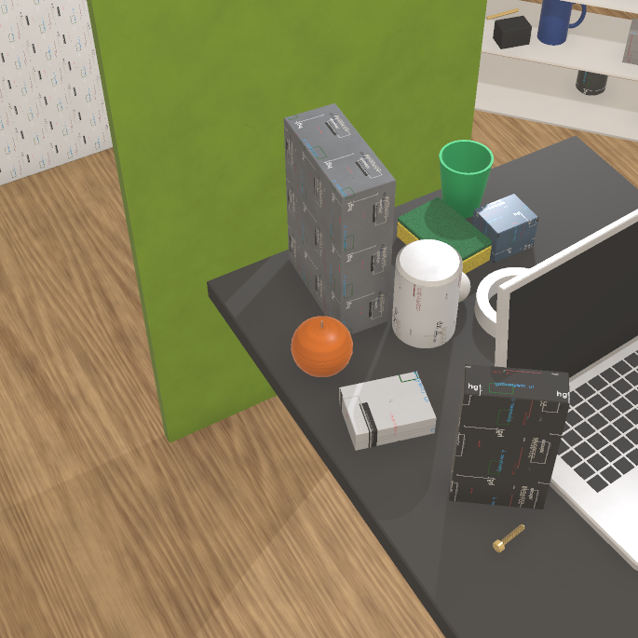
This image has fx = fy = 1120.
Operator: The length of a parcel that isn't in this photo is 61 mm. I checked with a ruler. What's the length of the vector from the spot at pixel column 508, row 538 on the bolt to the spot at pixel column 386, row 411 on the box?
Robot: Around 185 mm.
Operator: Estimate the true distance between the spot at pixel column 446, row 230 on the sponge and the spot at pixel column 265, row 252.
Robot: Around 452 mm.
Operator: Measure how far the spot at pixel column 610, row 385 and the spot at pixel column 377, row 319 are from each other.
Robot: Around 273 mm.
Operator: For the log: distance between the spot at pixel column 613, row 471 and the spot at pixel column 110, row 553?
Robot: Around 941 mm.
